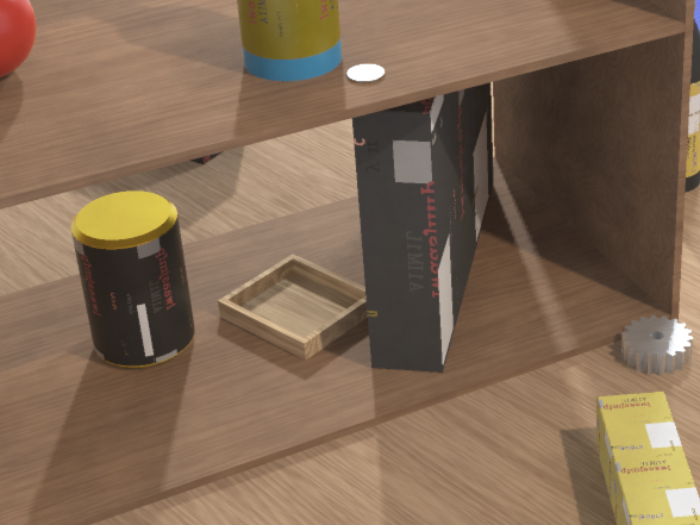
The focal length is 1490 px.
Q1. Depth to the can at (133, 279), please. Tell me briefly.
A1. 105 cm.

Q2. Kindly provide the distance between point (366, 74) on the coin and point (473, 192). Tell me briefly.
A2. About 25.3 cm.

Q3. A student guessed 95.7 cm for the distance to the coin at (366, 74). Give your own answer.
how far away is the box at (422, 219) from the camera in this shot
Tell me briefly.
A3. Around 99.5 cm.

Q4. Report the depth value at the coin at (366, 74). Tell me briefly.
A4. Its depth is about 93.1 cm.

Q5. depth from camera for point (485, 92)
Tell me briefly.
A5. The depth is 119.3 cm.

